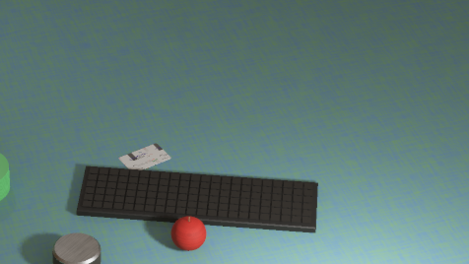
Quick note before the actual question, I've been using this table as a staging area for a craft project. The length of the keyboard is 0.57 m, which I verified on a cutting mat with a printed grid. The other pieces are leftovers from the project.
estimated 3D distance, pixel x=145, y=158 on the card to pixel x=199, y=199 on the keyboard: 0.23 m
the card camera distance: 4.21 m
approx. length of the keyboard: 0.57 m
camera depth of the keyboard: 4.06 m
